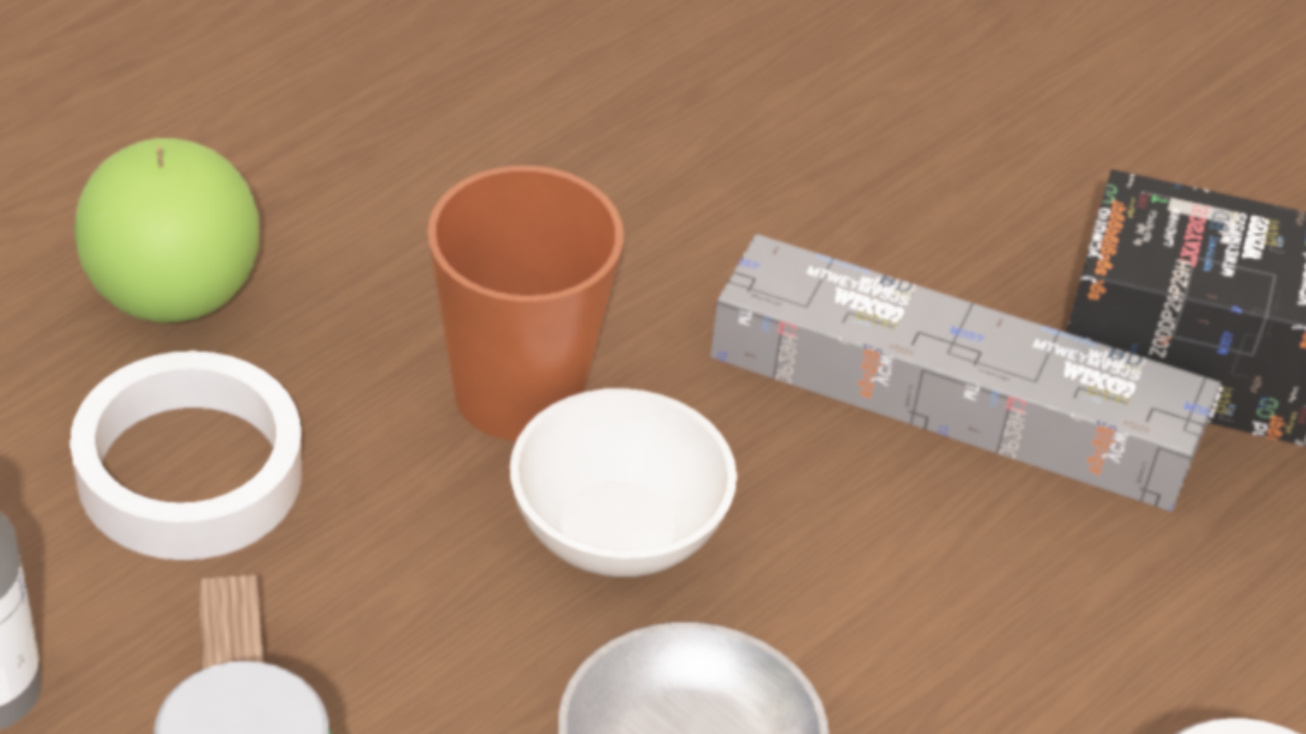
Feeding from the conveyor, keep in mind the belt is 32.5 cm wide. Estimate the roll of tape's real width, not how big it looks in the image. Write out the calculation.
Distance from the camera ≈ 108.9 cm
Opposite edges: (72, 455), (300, 455)
Size in the image = 300 - 72 = 228 px
Focal length ≈ 2640 px
True size = distance from the camera · size in the image / focal length = 108.9 · 228 / 2640 = 9.4 cm
